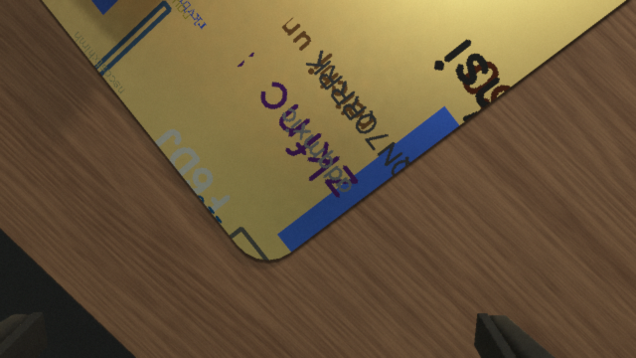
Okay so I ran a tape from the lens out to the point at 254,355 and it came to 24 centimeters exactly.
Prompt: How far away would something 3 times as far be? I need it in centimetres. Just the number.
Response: 72

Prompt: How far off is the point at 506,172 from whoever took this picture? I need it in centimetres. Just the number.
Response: 21.1

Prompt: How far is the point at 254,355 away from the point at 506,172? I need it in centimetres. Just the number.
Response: 14.4

